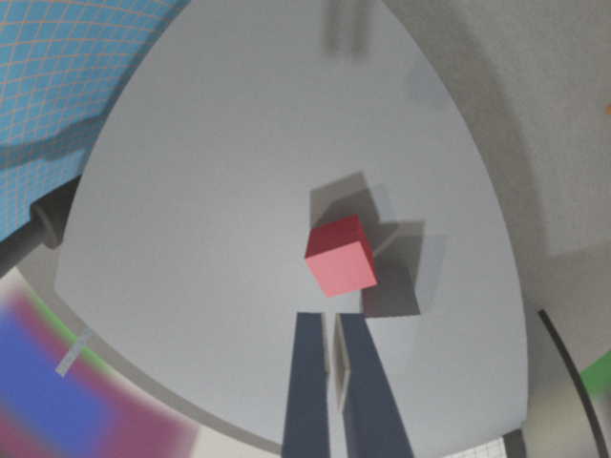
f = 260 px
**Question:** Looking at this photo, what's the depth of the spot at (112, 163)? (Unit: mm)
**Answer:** 220 mm.

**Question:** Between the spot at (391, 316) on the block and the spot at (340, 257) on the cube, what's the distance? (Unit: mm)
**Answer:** 65 mm.

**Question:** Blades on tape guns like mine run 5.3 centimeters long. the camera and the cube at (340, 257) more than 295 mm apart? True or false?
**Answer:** False.

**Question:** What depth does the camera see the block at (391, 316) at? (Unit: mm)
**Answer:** 190 mm.

